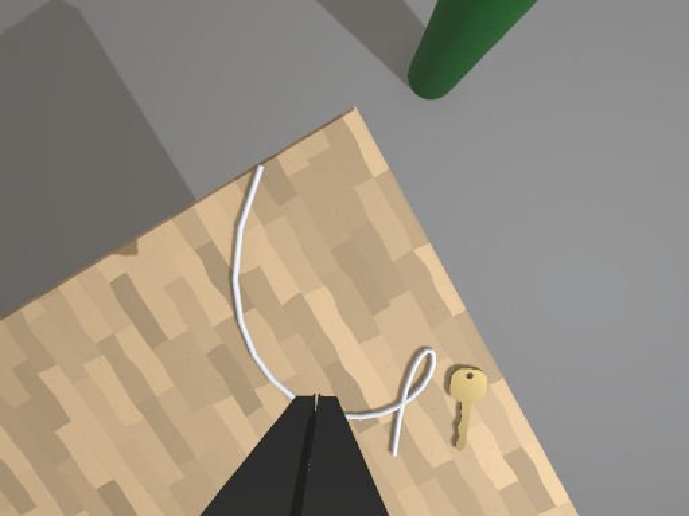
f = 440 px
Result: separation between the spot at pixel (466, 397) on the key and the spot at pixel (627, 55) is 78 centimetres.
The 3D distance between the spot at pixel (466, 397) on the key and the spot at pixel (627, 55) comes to 78 centimetres.
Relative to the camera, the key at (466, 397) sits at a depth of 23.2 centimetres.
